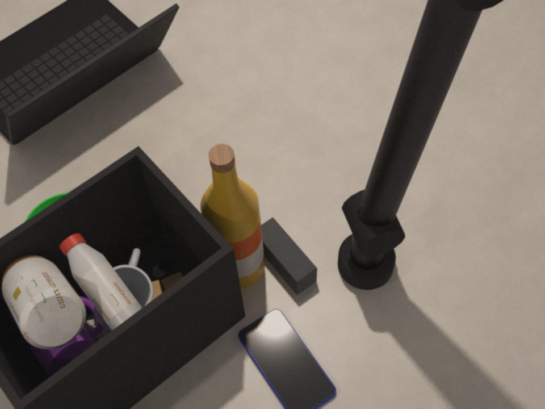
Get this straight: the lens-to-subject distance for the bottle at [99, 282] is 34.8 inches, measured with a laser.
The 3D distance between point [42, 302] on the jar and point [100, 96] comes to 21.7 inches.
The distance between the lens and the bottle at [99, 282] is 34.8 inches.
